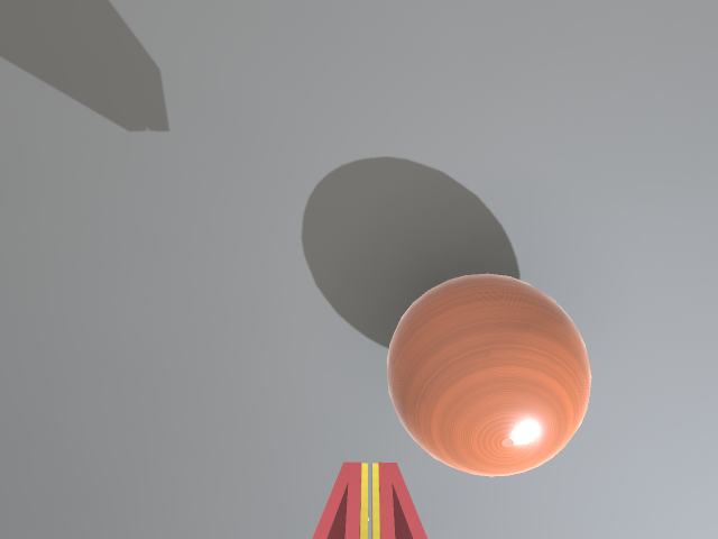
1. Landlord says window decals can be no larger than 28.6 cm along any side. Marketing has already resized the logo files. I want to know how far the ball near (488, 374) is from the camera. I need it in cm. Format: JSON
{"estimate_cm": 13.8}
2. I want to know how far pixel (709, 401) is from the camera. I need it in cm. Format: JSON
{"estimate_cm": 21.5}
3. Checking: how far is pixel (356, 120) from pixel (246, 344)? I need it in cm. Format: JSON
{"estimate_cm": 10.2}
